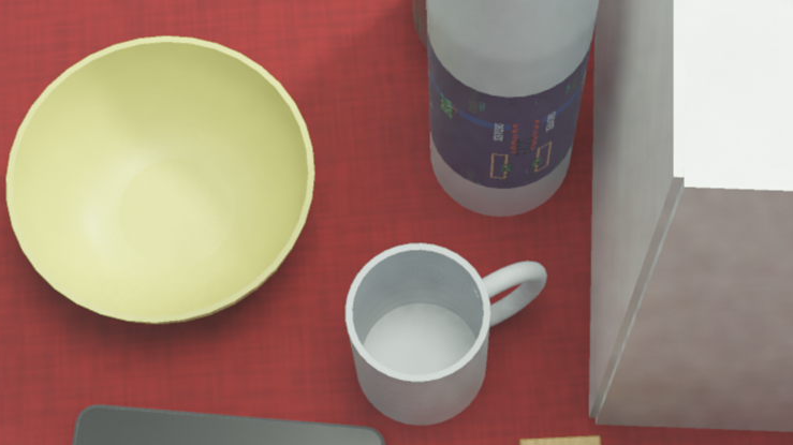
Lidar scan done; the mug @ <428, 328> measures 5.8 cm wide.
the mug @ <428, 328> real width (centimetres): 5.8
